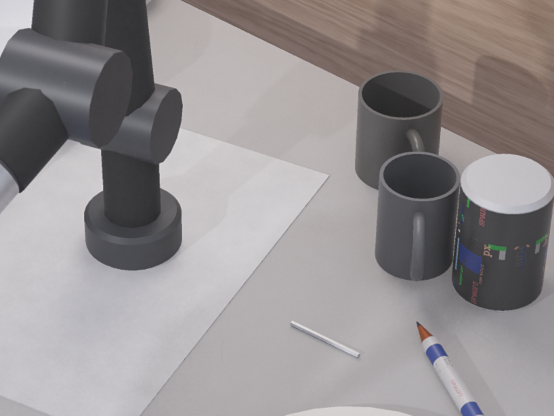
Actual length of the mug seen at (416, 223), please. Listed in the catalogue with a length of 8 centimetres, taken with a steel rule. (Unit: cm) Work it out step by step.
Real size = 8.0 cm (from the question)
There's nothing to calculate: the length is 8.0 cm.
